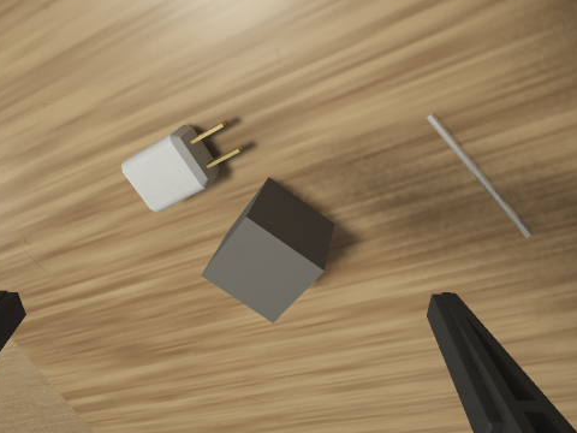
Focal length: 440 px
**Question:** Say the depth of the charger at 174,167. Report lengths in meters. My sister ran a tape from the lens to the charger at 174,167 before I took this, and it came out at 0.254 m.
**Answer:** 0.254 m.

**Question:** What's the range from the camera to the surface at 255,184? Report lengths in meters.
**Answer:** 0.28 m.

